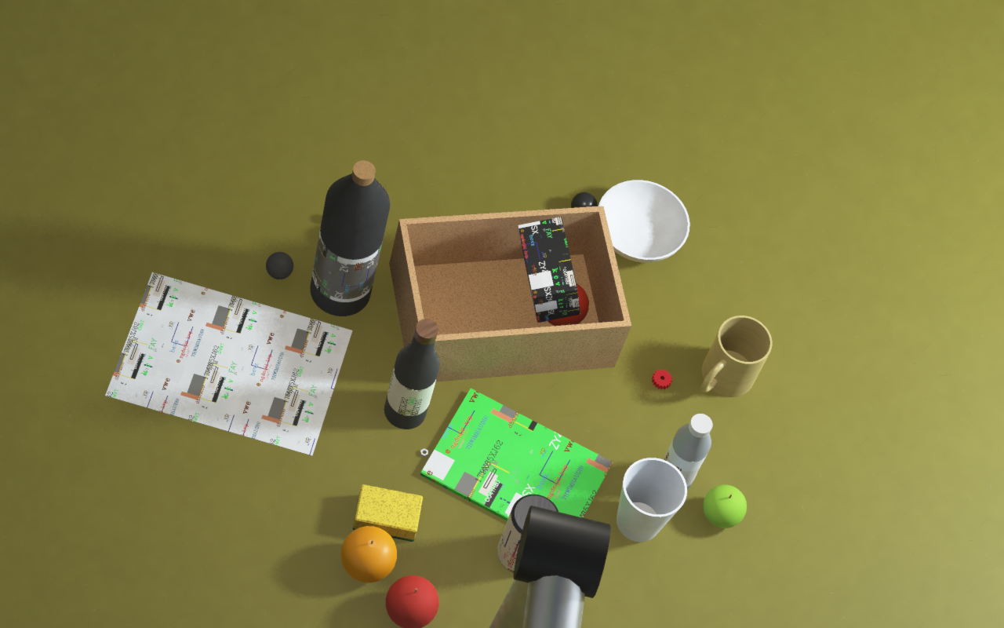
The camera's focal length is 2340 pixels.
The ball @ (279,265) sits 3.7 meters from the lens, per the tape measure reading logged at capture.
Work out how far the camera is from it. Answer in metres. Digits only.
3.7
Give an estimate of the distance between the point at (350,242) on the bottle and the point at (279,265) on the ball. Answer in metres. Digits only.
0.21
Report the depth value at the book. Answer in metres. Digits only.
3.63
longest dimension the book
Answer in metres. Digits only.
0.25
